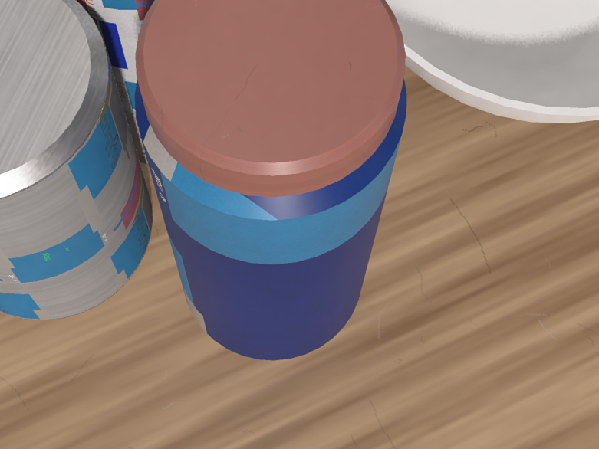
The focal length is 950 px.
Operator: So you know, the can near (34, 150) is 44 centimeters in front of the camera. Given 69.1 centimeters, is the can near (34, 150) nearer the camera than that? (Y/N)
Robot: Y
